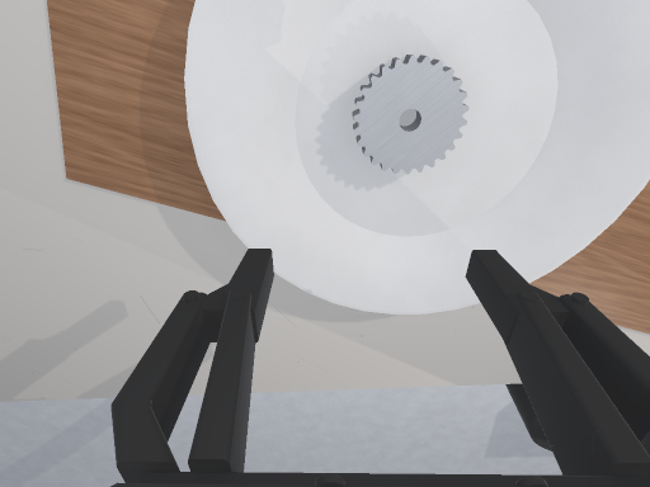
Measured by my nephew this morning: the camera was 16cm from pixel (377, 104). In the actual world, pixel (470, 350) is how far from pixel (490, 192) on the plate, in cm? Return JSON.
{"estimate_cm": 14}
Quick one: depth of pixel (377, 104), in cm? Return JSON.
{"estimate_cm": 16}
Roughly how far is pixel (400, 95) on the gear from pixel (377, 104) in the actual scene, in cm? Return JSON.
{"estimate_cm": 1.1}
